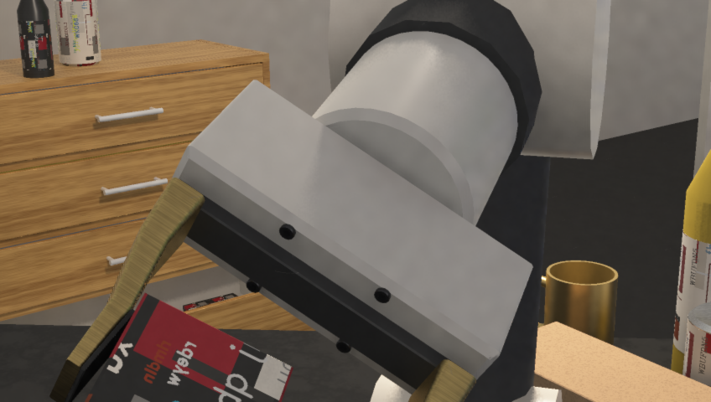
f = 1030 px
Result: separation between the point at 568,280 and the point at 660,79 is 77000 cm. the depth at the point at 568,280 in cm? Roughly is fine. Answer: 104 cm
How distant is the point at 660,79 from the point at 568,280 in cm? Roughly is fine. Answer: About 413 cm, going by the photo. Is 77000 cm a typo?
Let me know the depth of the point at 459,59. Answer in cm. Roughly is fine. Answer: 37 cm
